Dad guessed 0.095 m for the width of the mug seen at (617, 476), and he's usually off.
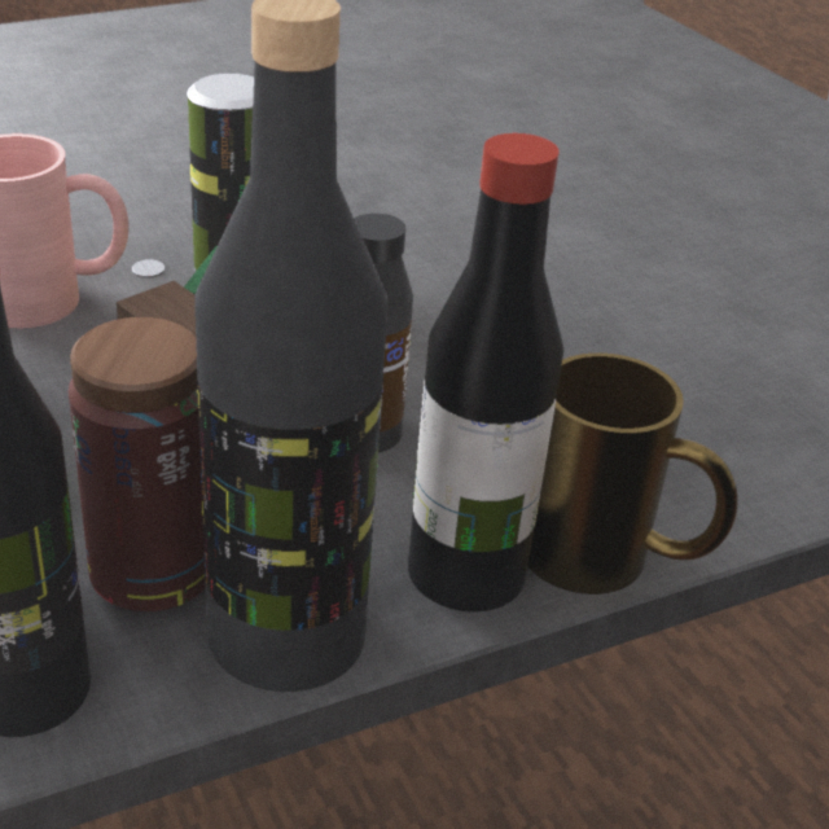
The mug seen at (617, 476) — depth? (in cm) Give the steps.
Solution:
Real size ≈ 8.9 cm
Opposite edges: (546, 465), (737, 497)
Apparent size = √((737 − 546)² + (497 − 465)²) = 194 px
Focal length ≈ 1260 px
Distance = focal length × real size / apparent size = 1260 × 8.9 / 194 = 57.8 cm
